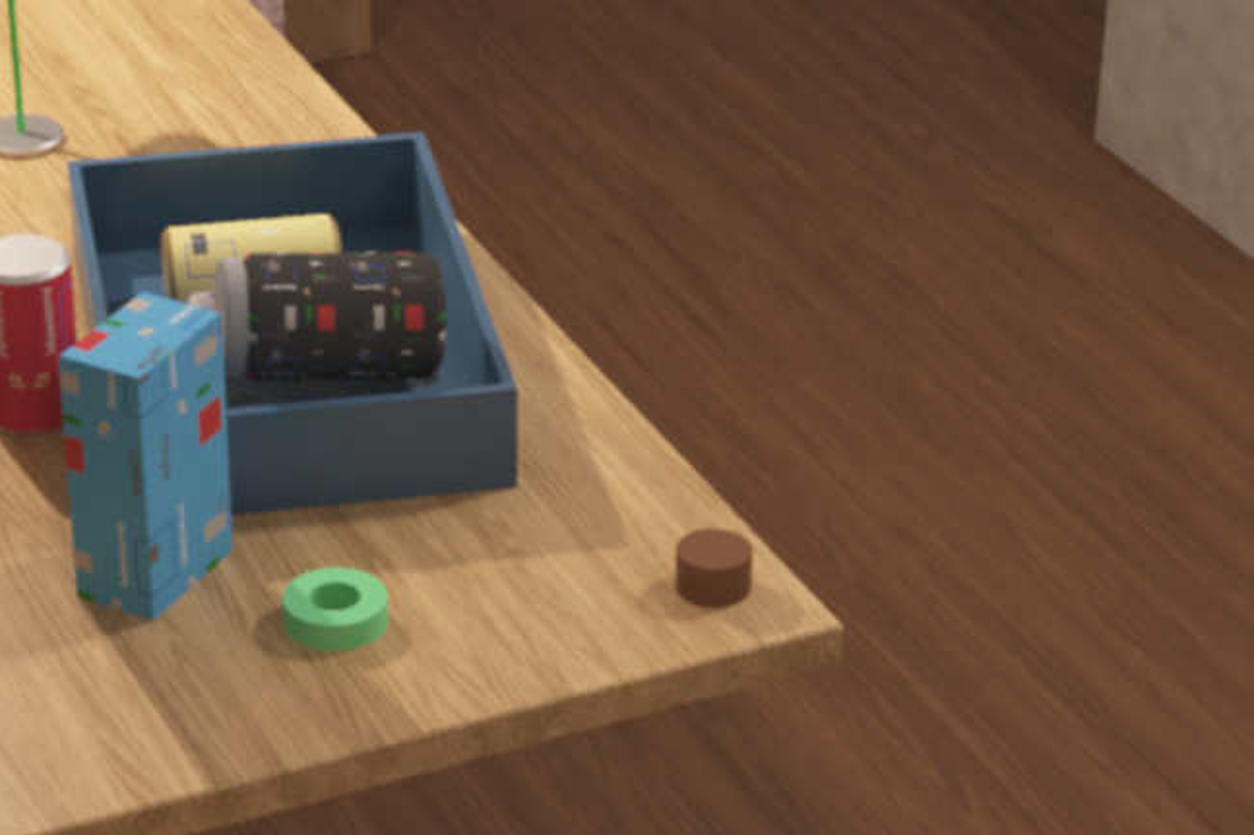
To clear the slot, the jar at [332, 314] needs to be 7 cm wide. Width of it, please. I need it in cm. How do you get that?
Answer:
Distance from the camera: about 237.9 cm
Edge pixels: (329, 252), (329, 378)
Size in the image = 378 - 252 = 126 px
Focal length: about 3660 px
Physical size = distance from the camera * size in the image / focal length = 237.9 * 126 / 3660 = 8.2 cm
